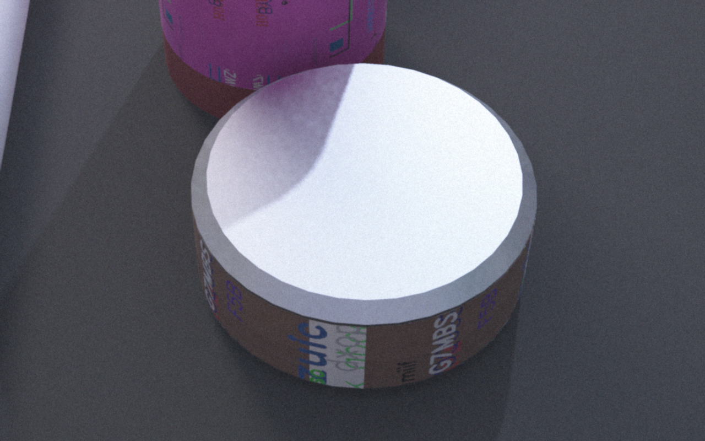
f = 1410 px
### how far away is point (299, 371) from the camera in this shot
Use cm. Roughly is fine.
About 34 centimetres.

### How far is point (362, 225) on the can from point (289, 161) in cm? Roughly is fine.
3 centimetres or so.

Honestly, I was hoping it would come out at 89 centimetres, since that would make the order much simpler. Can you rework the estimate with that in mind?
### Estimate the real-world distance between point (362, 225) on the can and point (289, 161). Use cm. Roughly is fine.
Around 3 centimetres.

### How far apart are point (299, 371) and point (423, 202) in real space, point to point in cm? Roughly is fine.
Around 5 centimetres, point to point.

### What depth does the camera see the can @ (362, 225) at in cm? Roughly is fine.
Its depth is about 33 centimetres.

